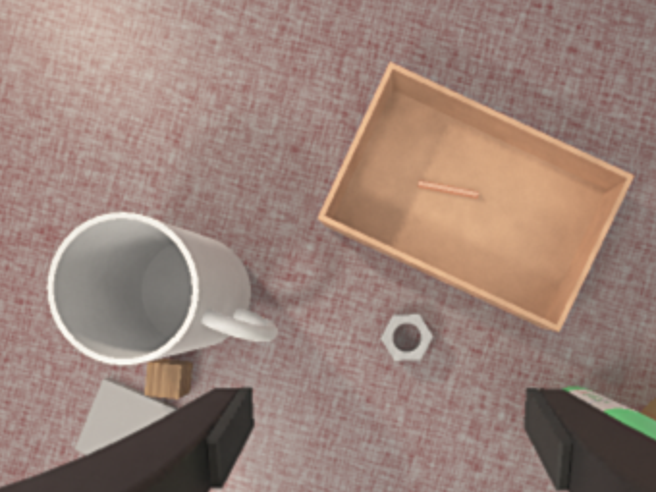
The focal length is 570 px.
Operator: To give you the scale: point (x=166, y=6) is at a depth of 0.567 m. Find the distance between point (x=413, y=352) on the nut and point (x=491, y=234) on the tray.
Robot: It comes to 0.127 m.
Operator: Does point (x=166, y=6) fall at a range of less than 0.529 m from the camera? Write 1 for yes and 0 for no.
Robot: 0
